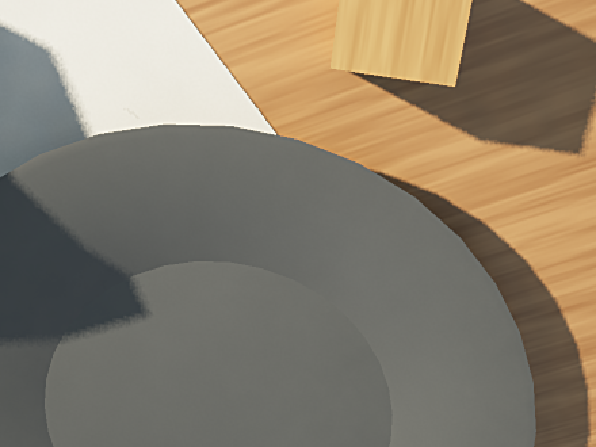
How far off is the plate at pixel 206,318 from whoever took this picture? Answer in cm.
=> 19.5
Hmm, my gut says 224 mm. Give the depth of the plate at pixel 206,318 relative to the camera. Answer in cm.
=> 19.5
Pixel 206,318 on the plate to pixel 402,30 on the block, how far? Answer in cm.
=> 10.8
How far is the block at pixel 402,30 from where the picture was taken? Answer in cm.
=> 14
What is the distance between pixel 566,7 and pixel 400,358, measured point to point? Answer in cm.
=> 11.5
